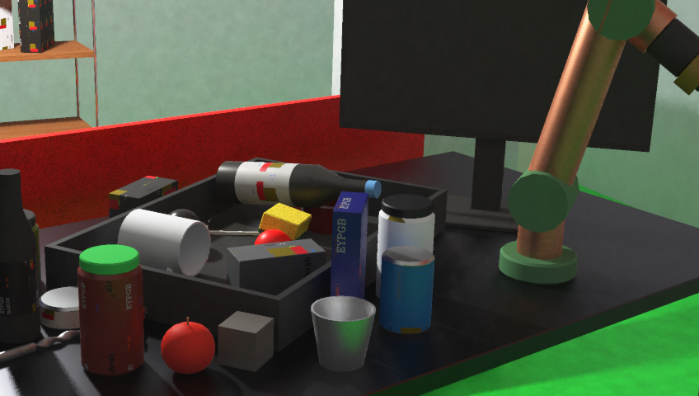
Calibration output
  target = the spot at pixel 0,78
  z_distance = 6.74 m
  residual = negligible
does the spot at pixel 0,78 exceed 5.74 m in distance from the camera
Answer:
yep
